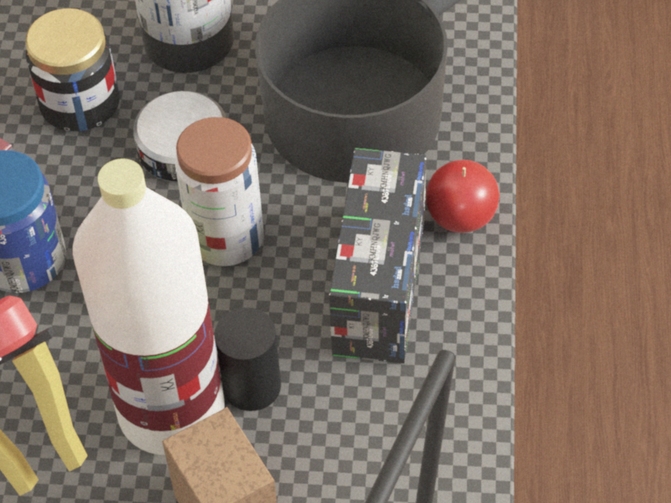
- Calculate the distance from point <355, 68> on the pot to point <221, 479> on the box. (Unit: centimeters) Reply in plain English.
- 49.5cm
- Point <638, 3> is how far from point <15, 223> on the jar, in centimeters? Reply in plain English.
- The distance is about 161.5cm.
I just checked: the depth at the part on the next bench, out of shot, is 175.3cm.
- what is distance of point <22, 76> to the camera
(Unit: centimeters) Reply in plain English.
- Point <22, 76> sits about 154.3cm away.
